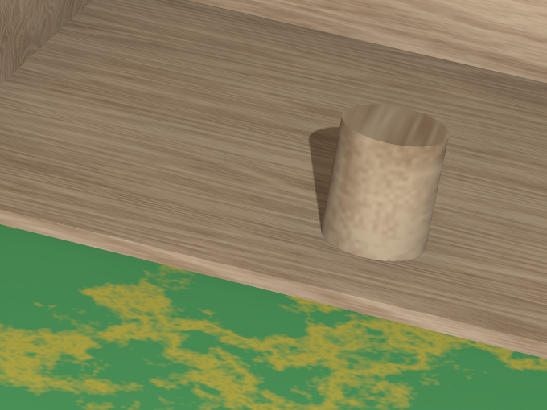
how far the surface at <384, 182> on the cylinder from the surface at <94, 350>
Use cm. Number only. 14.3
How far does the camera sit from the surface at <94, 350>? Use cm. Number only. 81.1
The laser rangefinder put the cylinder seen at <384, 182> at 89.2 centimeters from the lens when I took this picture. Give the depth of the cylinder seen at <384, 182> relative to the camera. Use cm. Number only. 89.2
